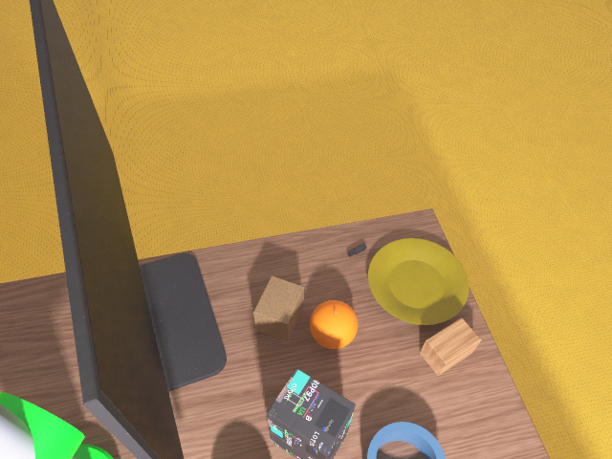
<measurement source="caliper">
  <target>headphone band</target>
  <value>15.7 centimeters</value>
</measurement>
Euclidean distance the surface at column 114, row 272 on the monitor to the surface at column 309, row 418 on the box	27.8 centimeters
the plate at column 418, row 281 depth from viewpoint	85.2 centimeters
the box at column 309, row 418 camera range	60.2 centimeters
